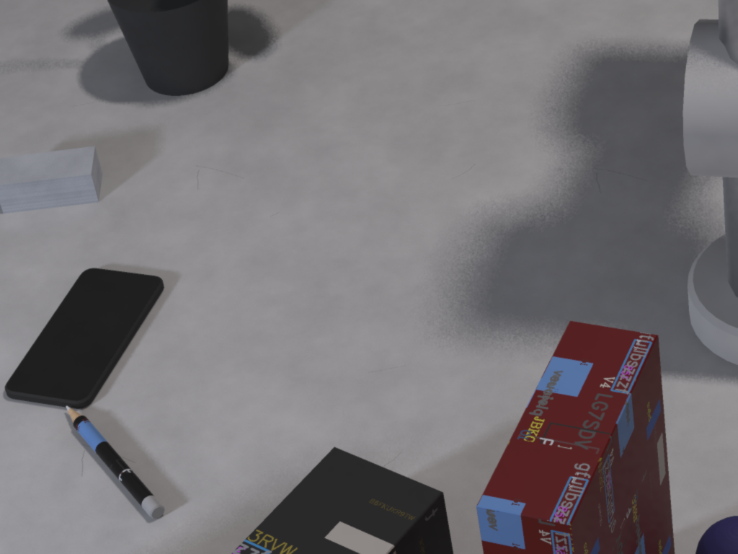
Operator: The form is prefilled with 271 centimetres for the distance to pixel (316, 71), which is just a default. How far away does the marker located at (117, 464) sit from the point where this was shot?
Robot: 157 centimetres
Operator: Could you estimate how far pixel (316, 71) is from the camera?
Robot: 194 centimetres
